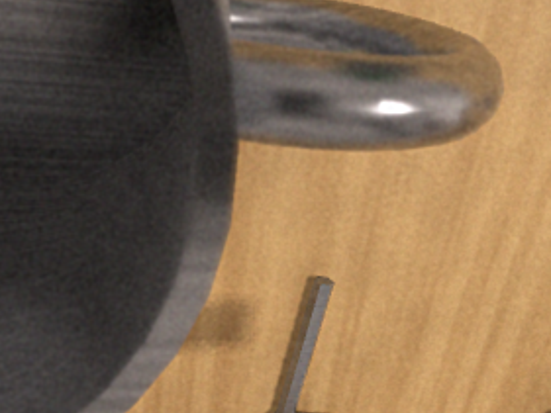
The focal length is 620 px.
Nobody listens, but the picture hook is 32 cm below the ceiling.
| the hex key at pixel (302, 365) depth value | 17 cm |
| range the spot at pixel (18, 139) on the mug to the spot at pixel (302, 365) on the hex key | 9 cm |
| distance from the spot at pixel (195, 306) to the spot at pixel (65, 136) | 9 cm |
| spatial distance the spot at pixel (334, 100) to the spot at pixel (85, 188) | 8 cm |
